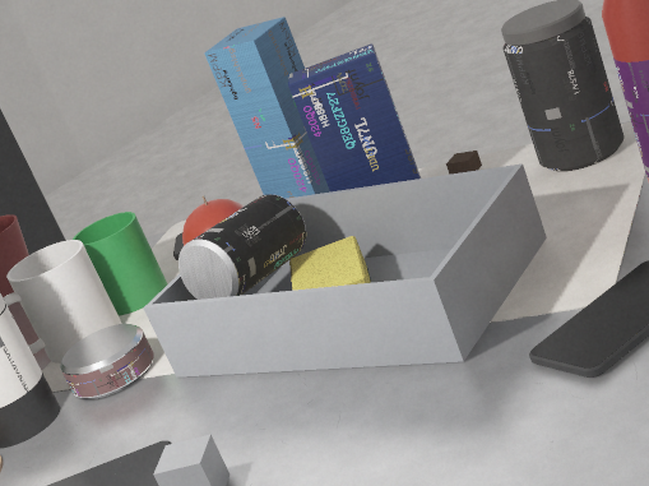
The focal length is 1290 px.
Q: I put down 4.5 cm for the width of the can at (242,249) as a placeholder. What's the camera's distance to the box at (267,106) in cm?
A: 131.3 cm
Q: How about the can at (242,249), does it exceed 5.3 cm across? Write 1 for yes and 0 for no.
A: 1
